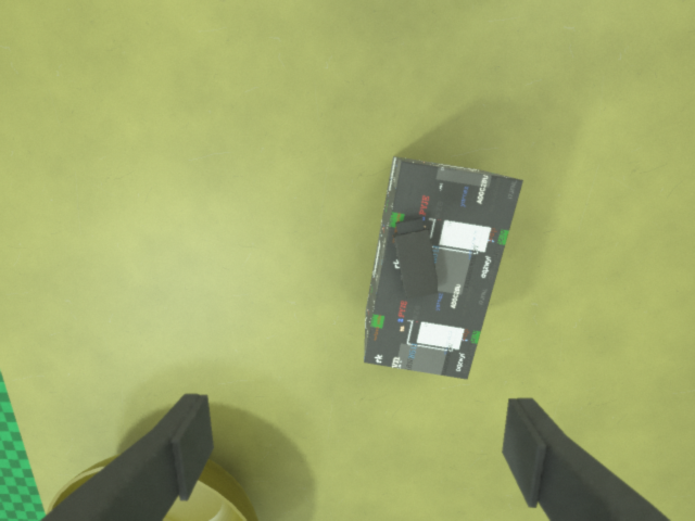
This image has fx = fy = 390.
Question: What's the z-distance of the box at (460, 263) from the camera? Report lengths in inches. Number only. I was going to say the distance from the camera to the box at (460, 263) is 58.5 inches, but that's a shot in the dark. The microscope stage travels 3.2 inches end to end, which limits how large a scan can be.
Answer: 8.6

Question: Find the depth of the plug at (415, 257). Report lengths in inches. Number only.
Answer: 8.3

